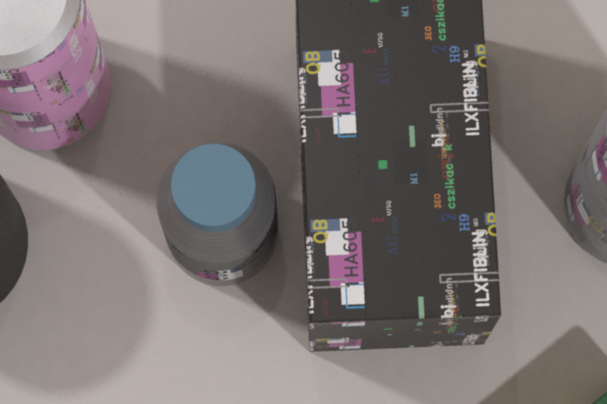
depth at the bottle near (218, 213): 79.5 centimetres
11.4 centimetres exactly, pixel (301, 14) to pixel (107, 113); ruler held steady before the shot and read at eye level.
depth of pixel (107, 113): 89.9 centimetres
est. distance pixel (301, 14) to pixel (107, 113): 11.4 centimetres
